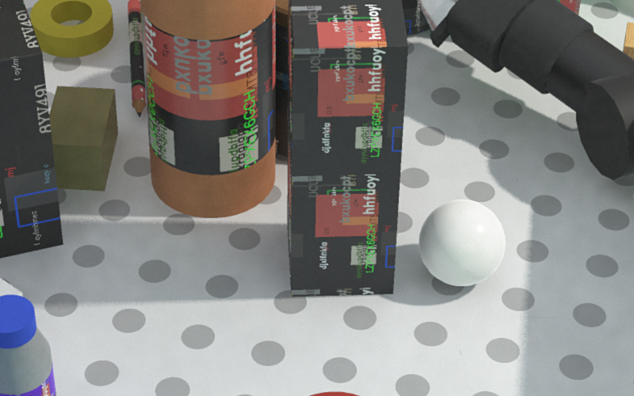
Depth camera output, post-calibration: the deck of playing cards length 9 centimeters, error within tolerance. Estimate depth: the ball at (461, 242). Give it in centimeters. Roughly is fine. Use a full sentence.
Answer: Seen from the camera, the ball at (461, 242) lies at a depth of 116 centimeters.
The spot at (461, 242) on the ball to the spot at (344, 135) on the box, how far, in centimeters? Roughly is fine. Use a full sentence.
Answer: The distance from the spot at (461, 242) on the ball to the spot at (344, 135) on the box is 12 centimeters.
